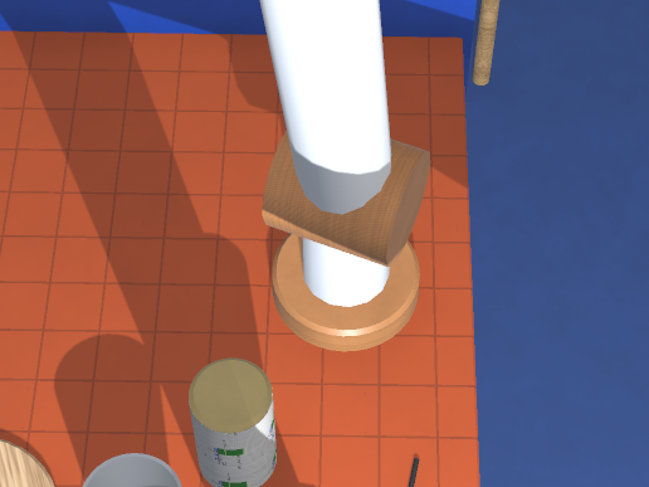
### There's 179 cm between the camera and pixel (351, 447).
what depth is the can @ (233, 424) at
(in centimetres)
162 centimeters.

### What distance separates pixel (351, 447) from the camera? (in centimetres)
179 centimeters.

